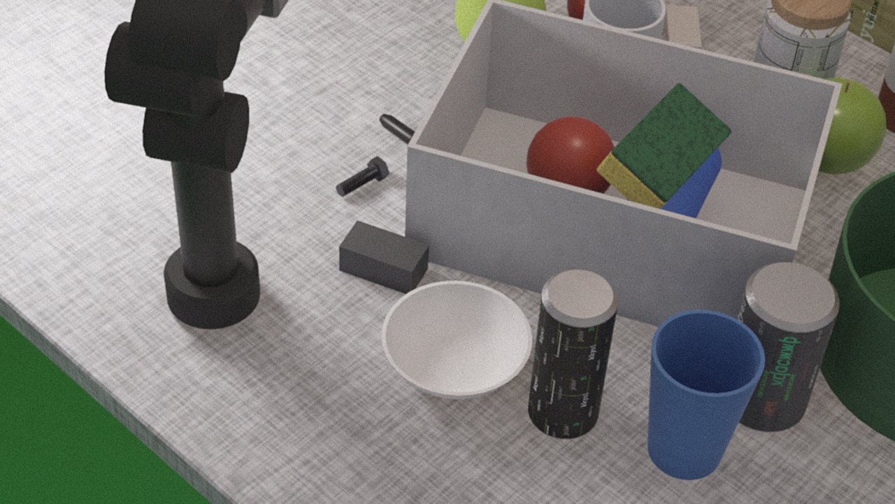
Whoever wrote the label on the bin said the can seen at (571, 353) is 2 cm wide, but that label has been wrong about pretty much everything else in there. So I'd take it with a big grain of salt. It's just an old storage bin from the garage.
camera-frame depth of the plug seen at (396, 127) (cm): 139
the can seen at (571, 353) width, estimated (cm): 5
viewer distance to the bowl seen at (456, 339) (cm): 123
